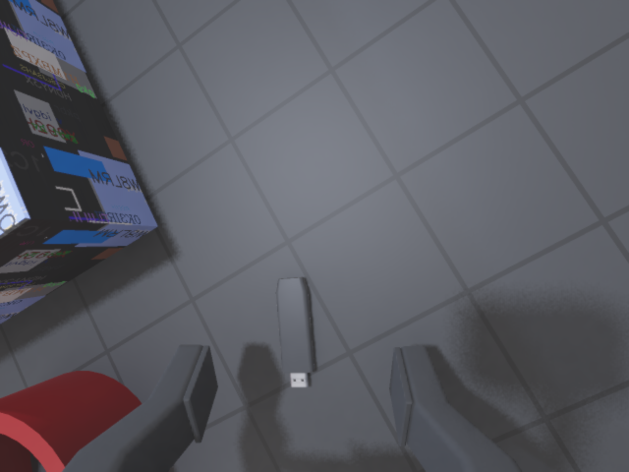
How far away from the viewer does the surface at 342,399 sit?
About 16.8 cm
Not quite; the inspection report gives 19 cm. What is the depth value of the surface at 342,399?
19 cm
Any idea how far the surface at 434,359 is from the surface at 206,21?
About 21.7 cm
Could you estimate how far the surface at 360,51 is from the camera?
About 19 cm
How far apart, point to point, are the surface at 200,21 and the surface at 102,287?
About 16.5 cm
